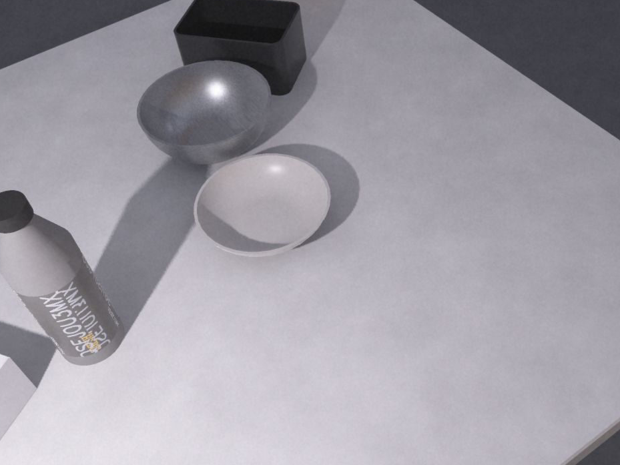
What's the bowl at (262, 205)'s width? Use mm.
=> Maybe 134mm.
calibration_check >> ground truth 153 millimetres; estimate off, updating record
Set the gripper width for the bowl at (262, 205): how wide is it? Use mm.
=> 153mm wide.
